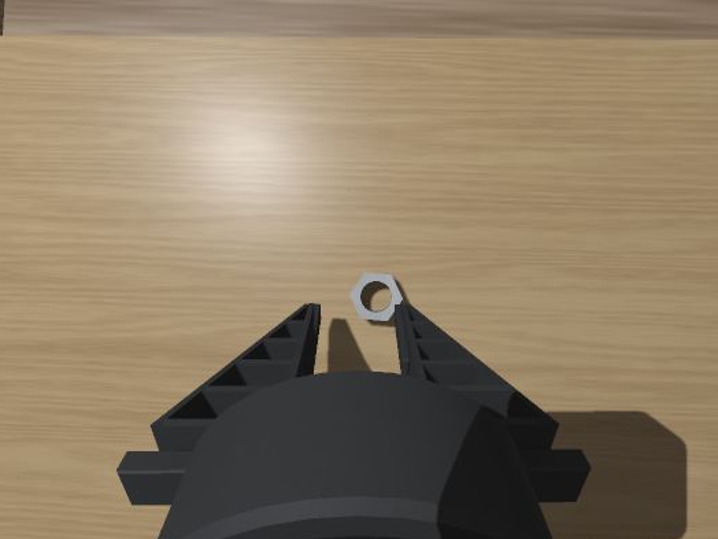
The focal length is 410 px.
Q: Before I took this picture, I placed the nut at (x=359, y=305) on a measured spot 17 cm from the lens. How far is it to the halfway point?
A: 8.5 cm
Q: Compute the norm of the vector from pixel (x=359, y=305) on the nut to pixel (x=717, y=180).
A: 15.9 cm
